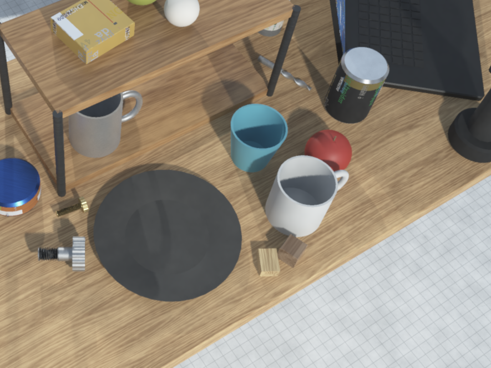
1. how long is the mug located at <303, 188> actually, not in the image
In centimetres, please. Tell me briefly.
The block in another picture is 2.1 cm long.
About 11.8 cm, I think.
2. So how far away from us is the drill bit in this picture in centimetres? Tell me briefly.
About 129.4 cm from the camera.
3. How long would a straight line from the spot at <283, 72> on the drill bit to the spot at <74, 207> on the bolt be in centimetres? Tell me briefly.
About 43.7 cm.
